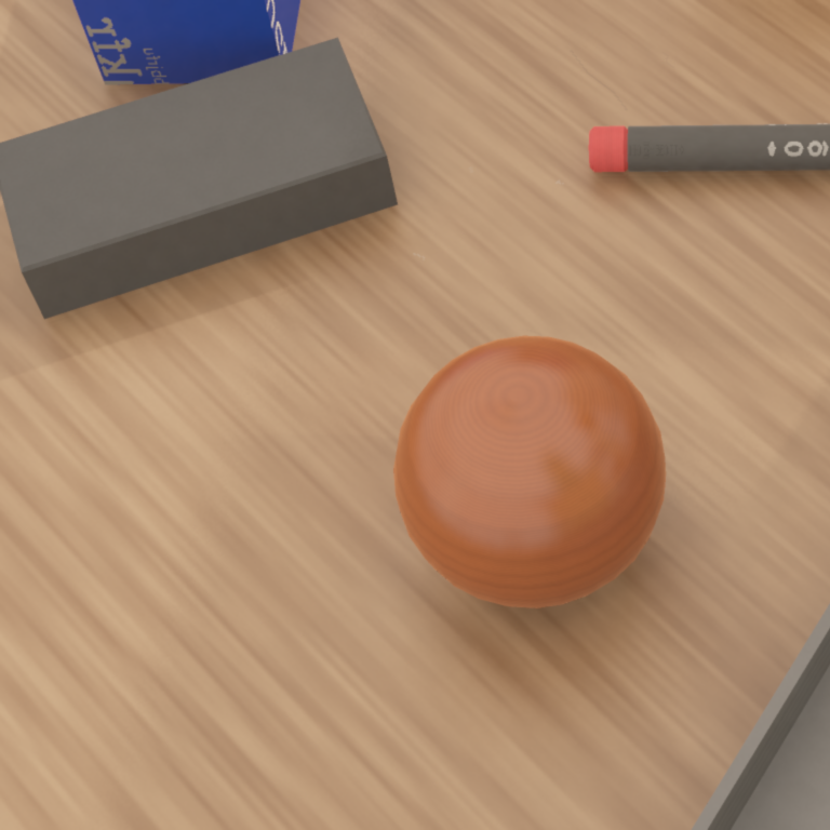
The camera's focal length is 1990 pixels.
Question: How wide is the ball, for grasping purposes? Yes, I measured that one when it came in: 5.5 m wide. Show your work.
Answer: 5.5 m can't be right, so I'll go by the picture.
Distance from the camera: about 40.6 cm
Edge pixels: (393, 472), (665, 472)
Size in pixels = 665 - 393 = 272 px
True size = distance from the camera * size in pixels / focal length = 40.6 * 272 / 1990 = 5.5 cm
